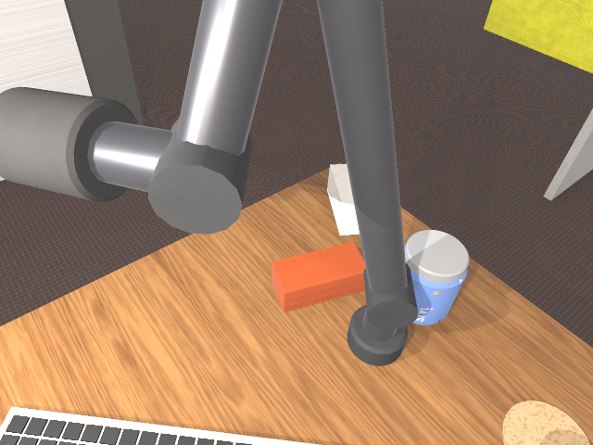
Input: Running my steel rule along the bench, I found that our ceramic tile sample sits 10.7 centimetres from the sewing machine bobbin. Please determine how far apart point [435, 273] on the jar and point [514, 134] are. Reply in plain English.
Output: Going straight from point [435, 273] on the jar to point [514, 134] covers 191 centimetres.
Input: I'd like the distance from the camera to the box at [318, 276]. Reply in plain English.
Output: The box at [318, 276] sits 57.8 centimetres from the camera.
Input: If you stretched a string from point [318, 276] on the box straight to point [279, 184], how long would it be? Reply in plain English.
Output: The distance from point [318, 276] on the box to point [279, 184] is 126.8 centimetres.
